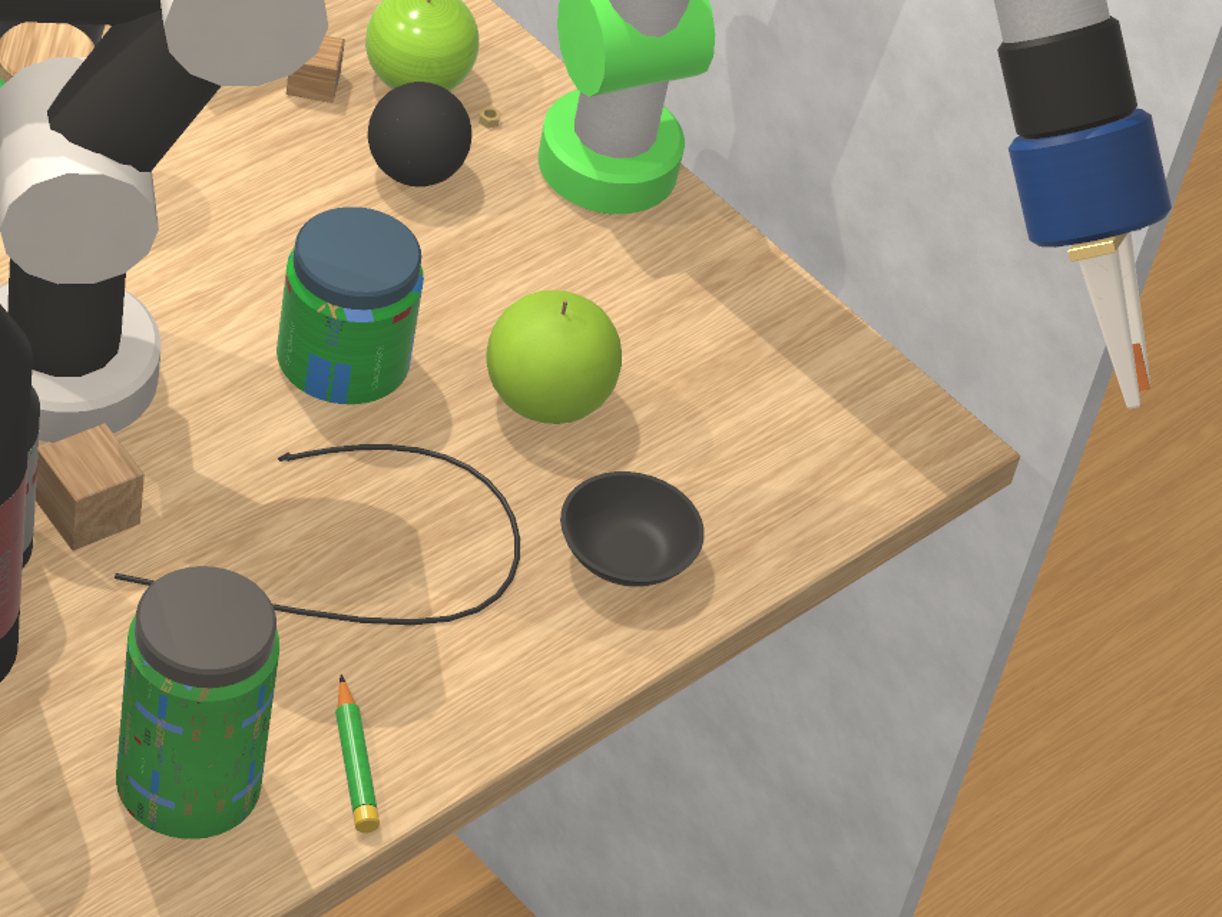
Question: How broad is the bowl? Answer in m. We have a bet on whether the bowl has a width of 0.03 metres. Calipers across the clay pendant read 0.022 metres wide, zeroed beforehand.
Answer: 0.08

